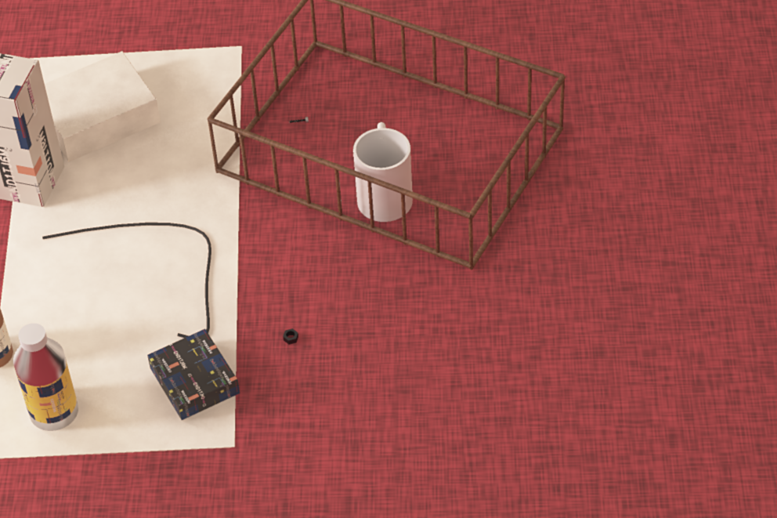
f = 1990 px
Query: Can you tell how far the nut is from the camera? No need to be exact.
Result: 2.3 meters
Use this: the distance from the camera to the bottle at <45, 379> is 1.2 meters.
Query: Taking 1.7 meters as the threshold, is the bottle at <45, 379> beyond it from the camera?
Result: No
